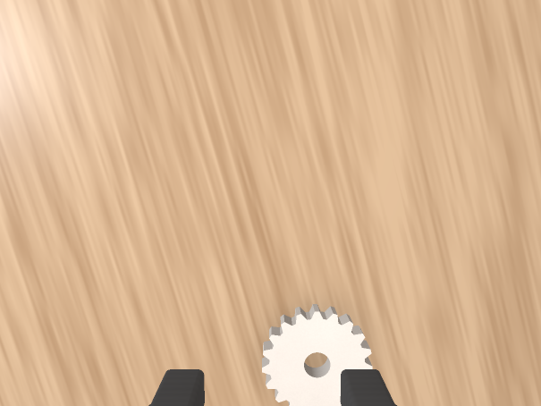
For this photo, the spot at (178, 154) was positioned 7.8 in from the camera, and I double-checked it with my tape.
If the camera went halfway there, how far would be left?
3.9 in.
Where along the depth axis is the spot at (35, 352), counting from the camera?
8.2 in.
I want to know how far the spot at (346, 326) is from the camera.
7.8 in.
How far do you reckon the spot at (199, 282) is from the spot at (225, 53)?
3.5 in.
